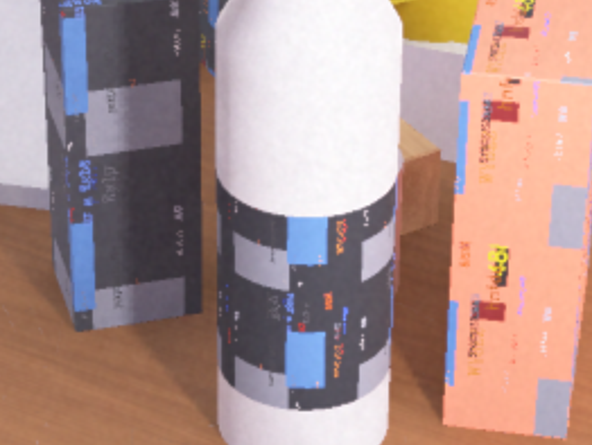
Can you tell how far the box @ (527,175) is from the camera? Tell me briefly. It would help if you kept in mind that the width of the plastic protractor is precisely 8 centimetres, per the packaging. 121.1 centimetres from the camera.
